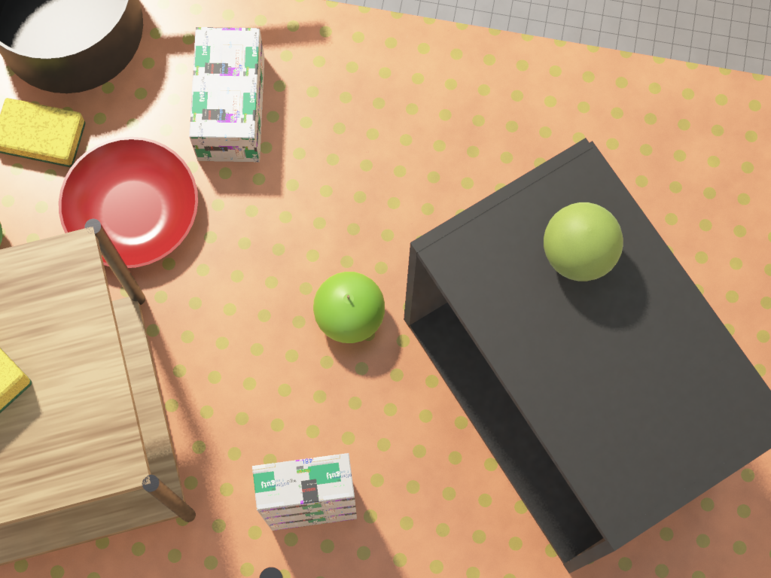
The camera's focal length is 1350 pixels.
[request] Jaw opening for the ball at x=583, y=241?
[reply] 6.5 centimeters
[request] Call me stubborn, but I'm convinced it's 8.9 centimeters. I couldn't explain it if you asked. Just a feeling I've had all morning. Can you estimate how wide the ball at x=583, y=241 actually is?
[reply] 6.5 centimeters
